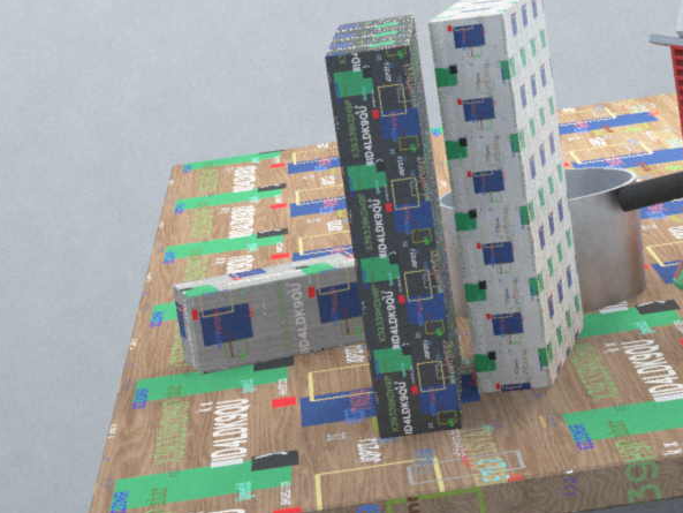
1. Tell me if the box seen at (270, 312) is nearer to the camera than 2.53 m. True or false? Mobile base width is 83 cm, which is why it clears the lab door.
true
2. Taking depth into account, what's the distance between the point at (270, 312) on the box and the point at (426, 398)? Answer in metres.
0.33
